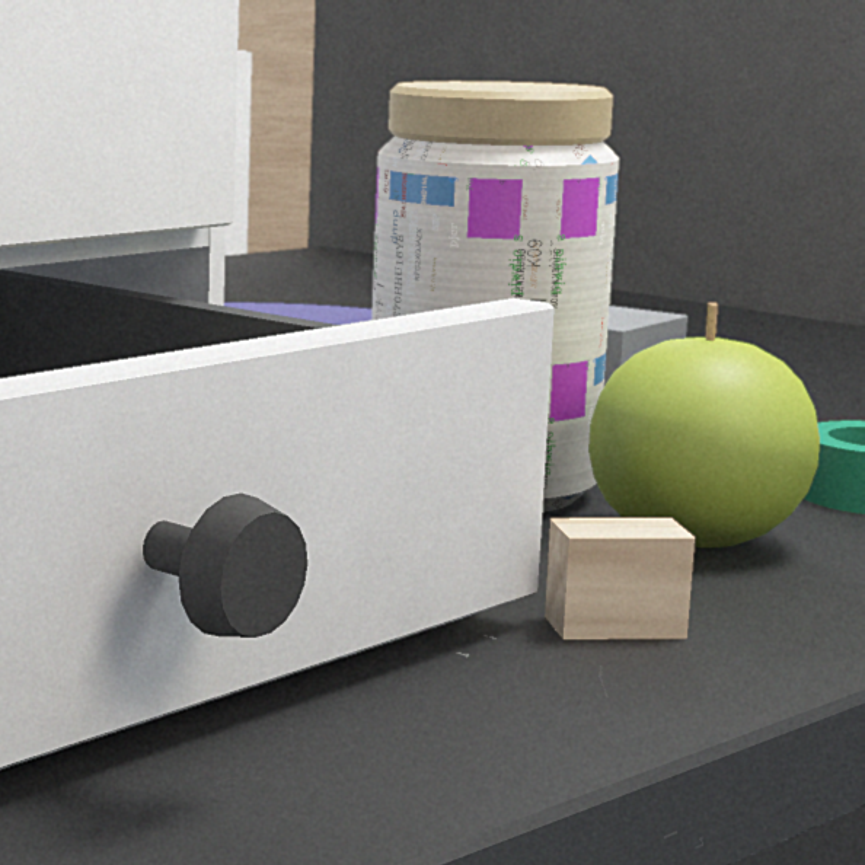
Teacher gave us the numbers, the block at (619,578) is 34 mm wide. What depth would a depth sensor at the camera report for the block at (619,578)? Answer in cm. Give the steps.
Actual span = 3.4 cm (from the question)
Edges: (548, 578), (690, 578)
Span in the image = 690 − 548 = 142 px
Focal length ≈ 2030 px
Depth = focal length × actual span ÷ span in the image = 2030 × 3.4 ÷ 142 = 48.6 cm
